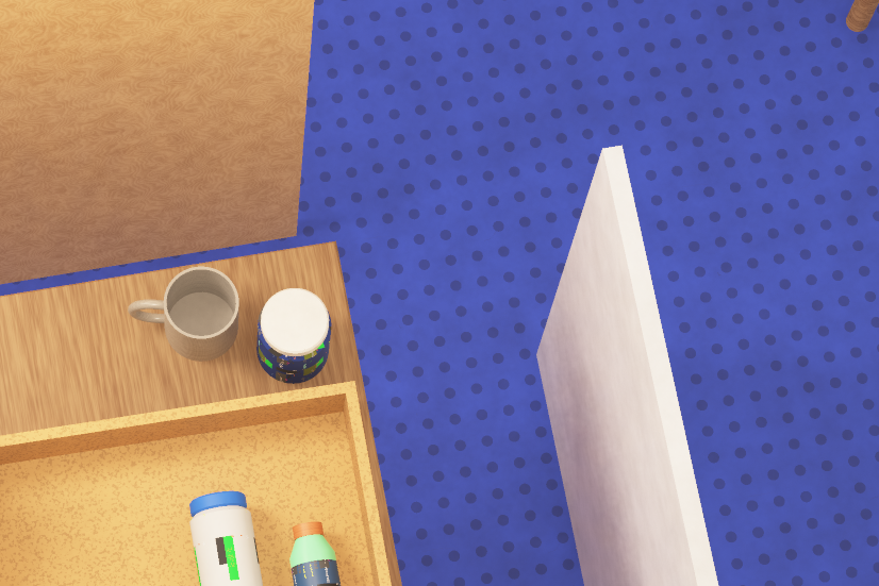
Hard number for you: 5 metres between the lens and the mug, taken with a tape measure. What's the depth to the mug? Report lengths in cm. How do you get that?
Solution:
Distance ≈ 500.0 cm (as stated)
So the depth is 500.0 cm.
